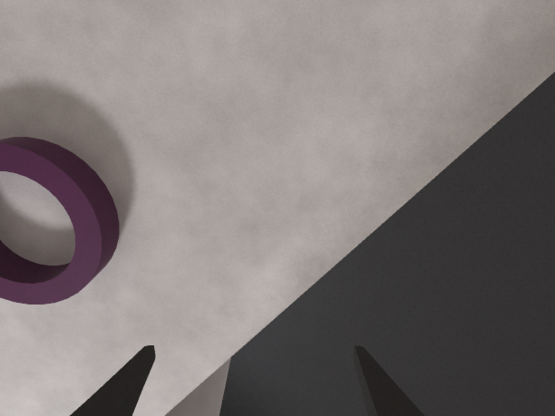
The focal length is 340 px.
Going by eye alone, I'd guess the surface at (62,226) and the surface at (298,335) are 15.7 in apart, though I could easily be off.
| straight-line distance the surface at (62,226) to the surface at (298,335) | 41.4 in |
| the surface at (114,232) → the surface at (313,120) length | 5.9 in |
